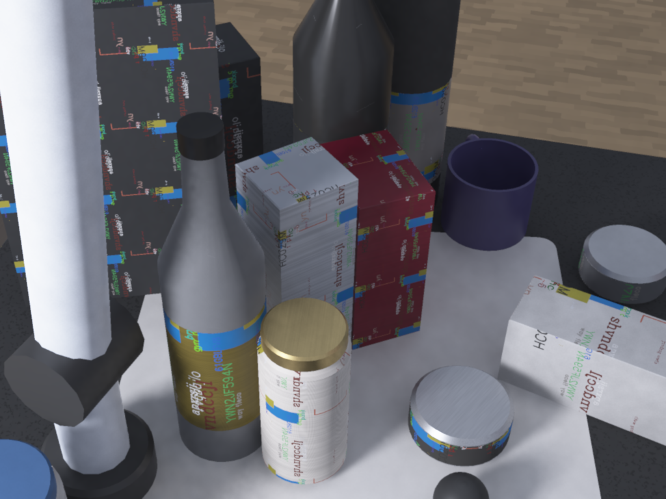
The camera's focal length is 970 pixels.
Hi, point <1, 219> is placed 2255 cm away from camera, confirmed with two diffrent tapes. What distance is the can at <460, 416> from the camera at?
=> Its depth is about 784mm.
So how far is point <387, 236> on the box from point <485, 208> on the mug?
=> Somewhere around 184mm.
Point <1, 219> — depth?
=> Roughly 2255mm. The 2255 cm figure must have the wrong number or unit.
